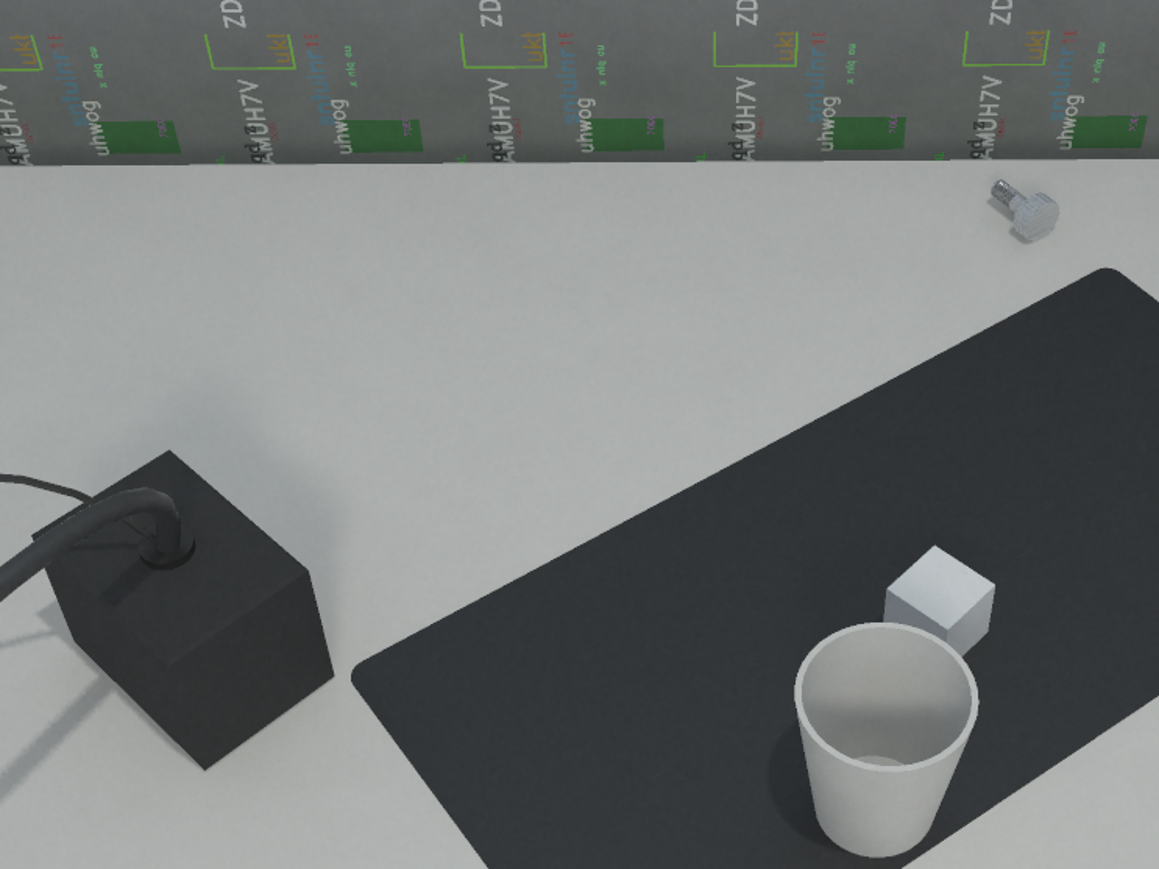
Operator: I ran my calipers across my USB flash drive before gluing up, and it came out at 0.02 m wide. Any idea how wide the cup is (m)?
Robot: 0.08 m
